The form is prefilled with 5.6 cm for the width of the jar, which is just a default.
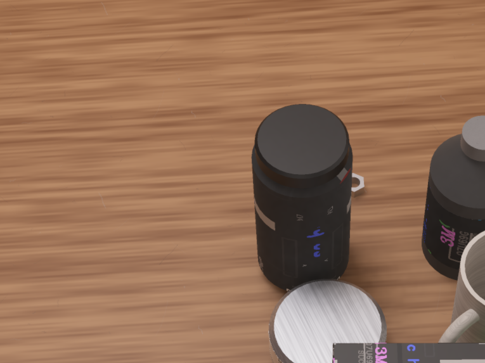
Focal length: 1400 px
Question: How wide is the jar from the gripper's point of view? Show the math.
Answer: Distance from the camera ≈ 97.8 cm
Opposite edges: (254, 200), (350, 194)
Size in the image = √((350 - 254)² + (200 - 194)²) = 96 px
Real size = distance from the camera · size in the image / focal length = 97.8 · 96 / 1400 = 6.7 cm
